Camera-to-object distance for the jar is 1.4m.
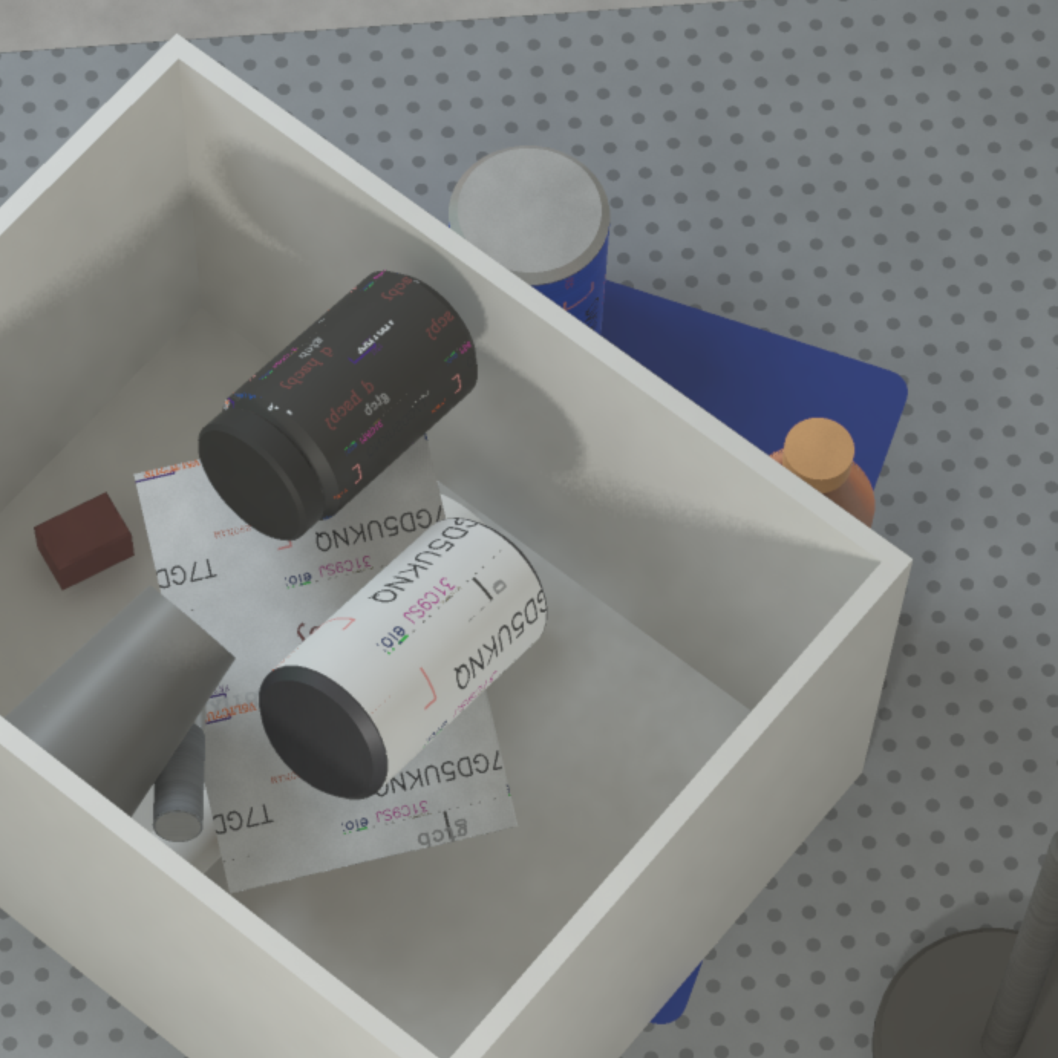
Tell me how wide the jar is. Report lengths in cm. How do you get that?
Distance ≈ 140.0 cm (your figure)
Edges: (286, 346), (391, 462)
Size in pixels = √((391 - 286)² + (462 - 346)²) = 156 px
Focal length ≈ 4250 px
Real size = distance × size in pixels / focal length = 140.0 × 156 / 4250 = 5.1 cm
